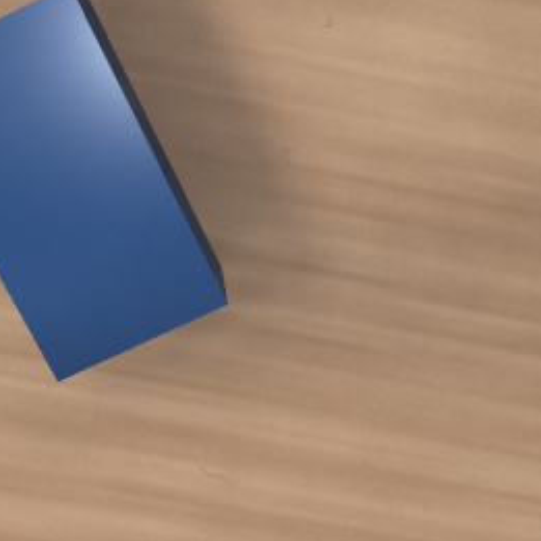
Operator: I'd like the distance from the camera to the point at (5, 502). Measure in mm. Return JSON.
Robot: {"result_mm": 160}
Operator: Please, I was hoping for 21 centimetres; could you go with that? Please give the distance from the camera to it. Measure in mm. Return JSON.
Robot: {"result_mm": 160}
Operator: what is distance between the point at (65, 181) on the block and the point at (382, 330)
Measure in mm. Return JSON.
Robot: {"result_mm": 62}
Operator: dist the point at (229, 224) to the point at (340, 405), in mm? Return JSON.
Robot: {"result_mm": 38}
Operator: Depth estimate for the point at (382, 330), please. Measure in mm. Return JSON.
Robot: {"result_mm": 157}
